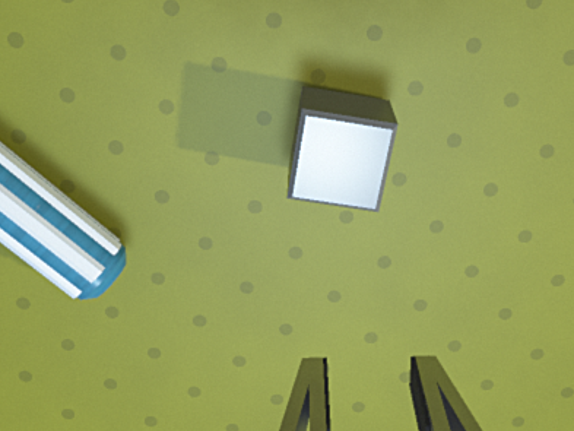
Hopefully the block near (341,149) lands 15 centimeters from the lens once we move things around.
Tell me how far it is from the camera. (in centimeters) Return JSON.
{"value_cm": 20.3}
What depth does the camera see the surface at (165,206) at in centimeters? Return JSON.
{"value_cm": 23.8}
